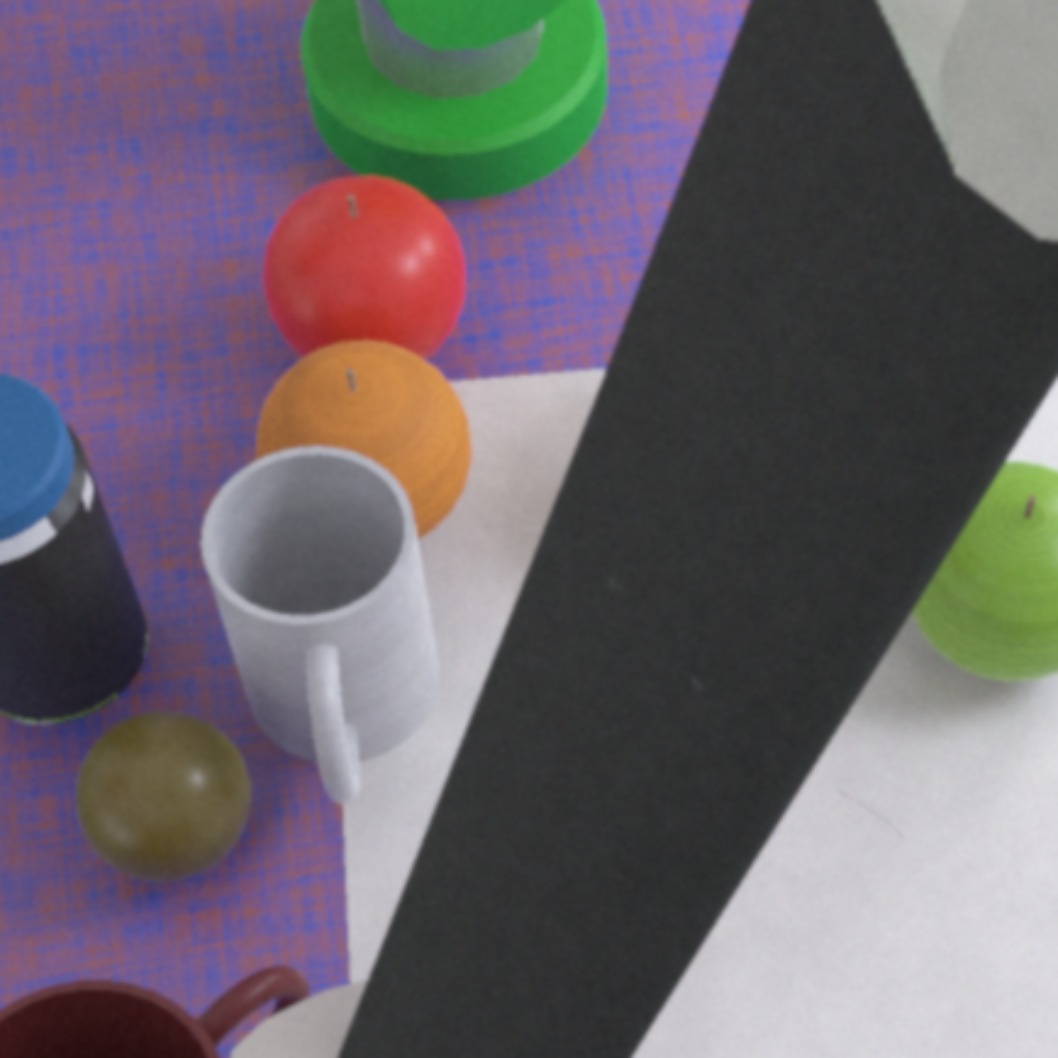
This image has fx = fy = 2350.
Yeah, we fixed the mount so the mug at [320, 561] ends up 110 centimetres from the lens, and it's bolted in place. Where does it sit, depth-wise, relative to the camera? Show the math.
Depth = 110.0 cm (as stated)
No estimate is needed, so the answer is 110.0 cm.
